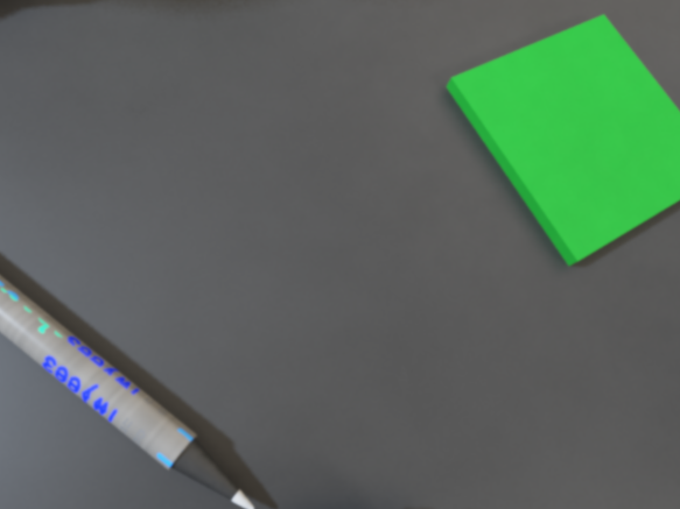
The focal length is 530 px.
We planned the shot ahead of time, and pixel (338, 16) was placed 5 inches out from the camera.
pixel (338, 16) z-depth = 5 inches
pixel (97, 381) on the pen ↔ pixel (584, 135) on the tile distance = 4.5 inches
